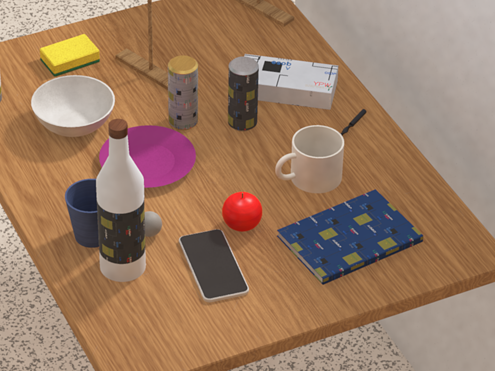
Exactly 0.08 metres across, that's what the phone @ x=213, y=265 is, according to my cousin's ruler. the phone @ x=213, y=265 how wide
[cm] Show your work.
Actual span ≈ 8.0 cm, as given
So the width is 8.0 cm.
